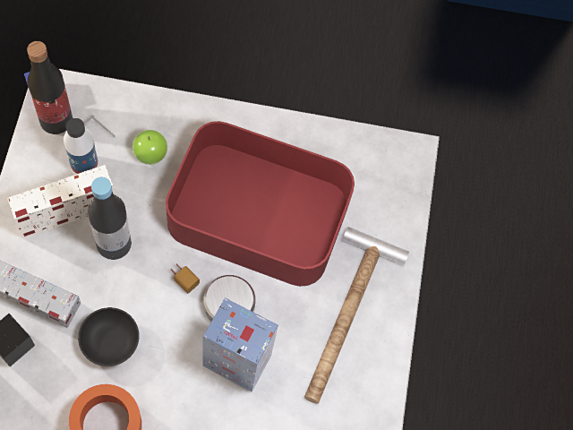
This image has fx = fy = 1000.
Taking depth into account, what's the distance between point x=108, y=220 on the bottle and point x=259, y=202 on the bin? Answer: It's about 0.3 m.
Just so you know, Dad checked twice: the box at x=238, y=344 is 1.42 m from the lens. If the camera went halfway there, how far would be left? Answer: That comes to 0.71 m.
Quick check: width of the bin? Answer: 0.29 m
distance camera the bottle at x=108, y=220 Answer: It's 1.51 m away.
